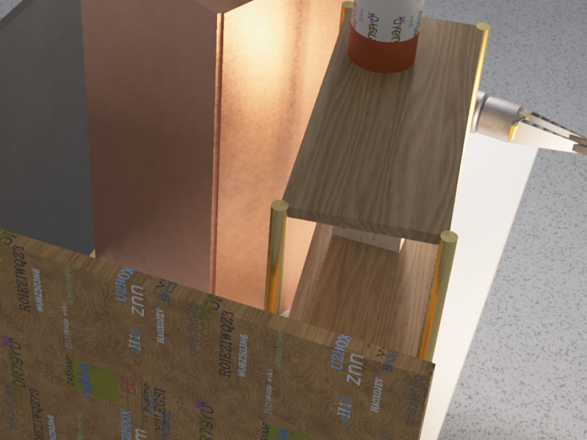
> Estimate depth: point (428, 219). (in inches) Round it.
44 inches.
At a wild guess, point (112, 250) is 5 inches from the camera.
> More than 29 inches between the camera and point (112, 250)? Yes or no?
Yes.
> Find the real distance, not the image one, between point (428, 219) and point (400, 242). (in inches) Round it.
14 inches.
